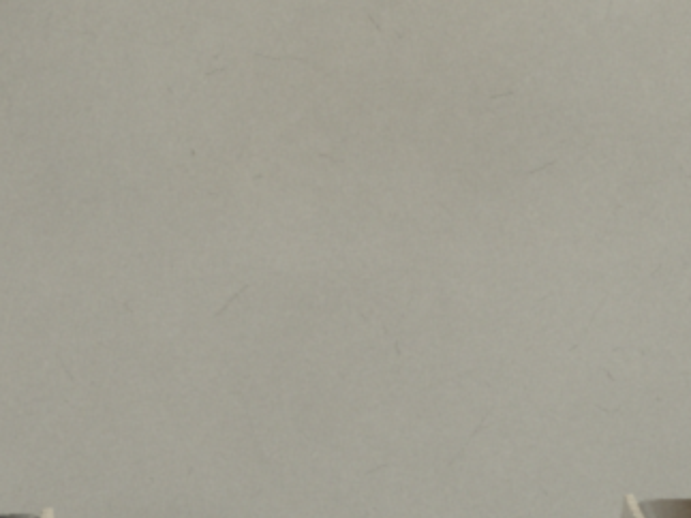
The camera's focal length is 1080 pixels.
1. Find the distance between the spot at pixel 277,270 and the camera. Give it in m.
0.249 metres
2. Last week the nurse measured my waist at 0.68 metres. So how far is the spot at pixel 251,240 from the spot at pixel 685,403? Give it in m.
0.119 metres
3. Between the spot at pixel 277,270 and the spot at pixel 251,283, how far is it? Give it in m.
0.007 metres
